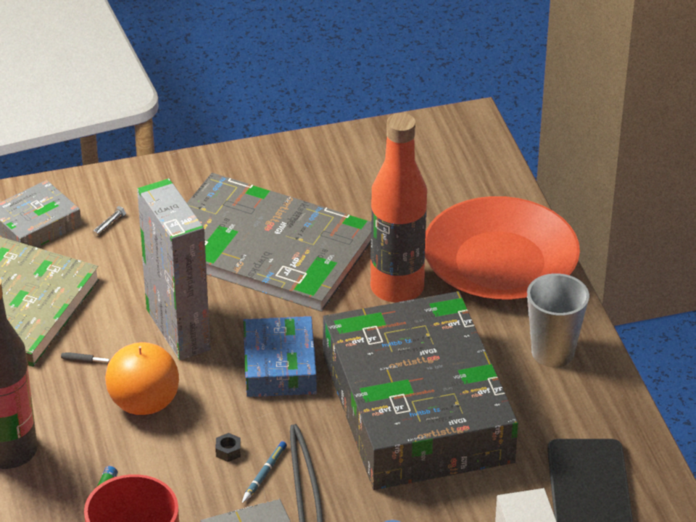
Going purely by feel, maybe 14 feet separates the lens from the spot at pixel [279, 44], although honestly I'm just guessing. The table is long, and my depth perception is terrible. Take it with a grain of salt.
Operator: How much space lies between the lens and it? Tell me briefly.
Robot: 14.3 feet from the camera.
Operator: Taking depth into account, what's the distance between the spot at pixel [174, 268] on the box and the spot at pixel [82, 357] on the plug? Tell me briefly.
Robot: They're about 0.5 feet apart.
